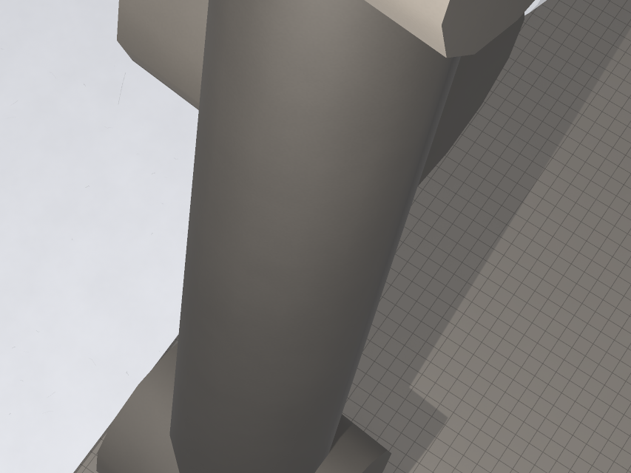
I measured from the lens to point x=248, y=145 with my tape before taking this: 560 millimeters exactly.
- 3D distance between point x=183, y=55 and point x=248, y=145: 98 millimeters
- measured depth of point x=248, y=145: 560 millimeters
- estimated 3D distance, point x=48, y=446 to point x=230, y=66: 1948 millimeters
